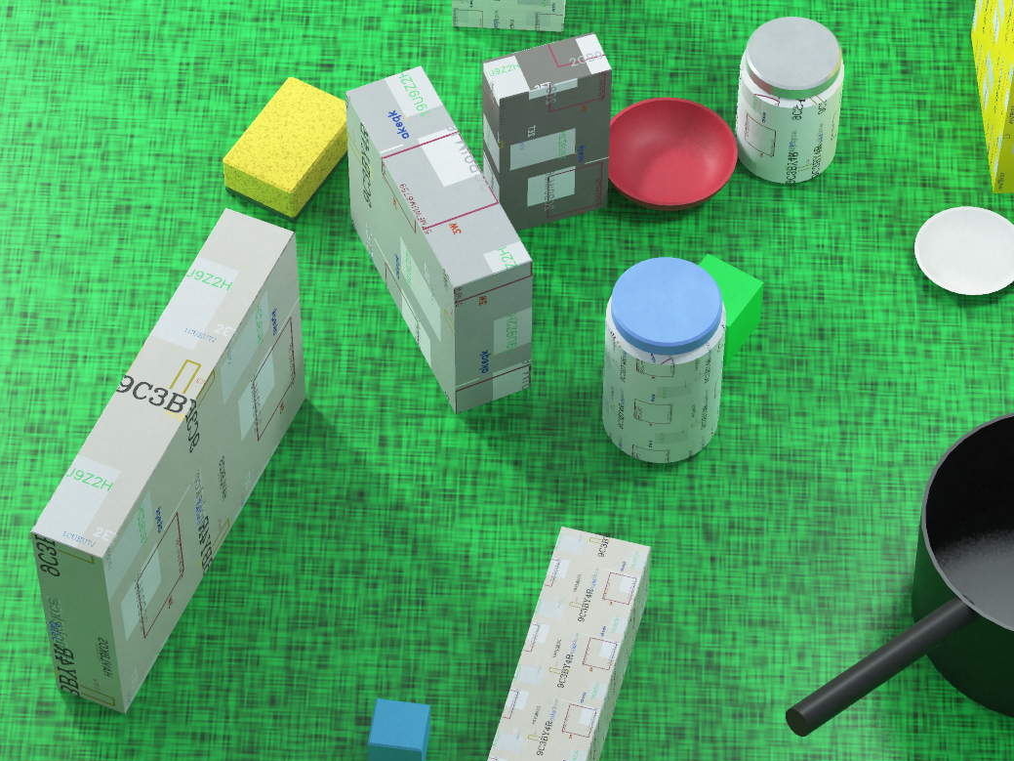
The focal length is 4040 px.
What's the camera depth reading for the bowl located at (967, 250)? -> 3.15 m
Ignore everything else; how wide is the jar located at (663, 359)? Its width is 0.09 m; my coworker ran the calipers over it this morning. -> 0.09 m
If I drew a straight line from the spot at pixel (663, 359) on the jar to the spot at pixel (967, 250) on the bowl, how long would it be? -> 0.36 m
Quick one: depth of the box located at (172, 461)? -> 2.94 m
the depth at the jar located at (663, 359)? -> 3.05 m
